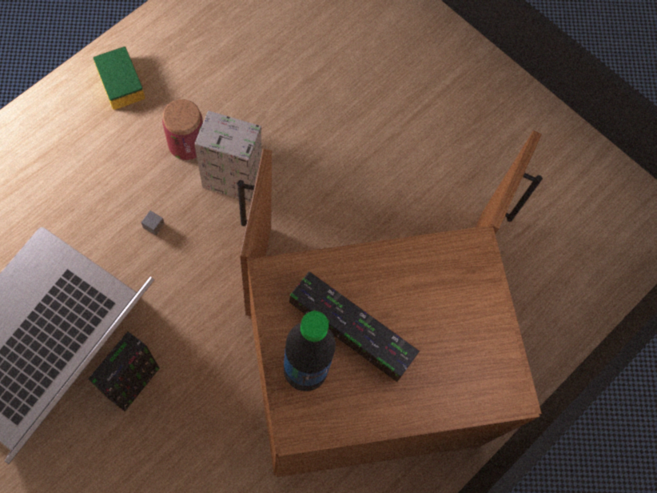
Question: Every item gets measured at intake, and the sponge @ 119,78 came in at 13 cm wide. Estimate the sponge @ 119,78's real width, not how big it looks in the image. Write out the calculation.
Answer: True span = 13.0 cm, as given
So the width is 13.0 cm.
